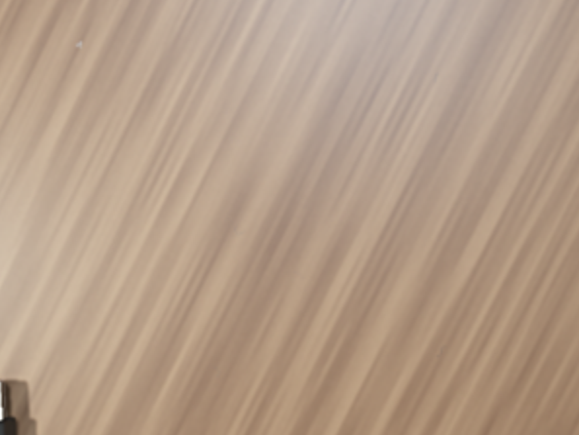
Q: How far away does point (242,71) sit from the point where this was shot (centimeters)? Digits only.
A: 29.4
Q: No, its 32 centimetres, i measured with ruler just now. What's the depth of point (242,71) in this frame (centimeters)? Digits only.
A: 32
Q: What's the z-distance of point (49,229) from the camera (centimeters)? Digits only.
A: 32.2
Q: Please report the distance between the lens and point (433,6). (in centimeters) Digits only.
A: 31.6
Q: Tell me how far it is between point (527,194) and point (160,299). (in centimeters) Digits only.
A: 12.8
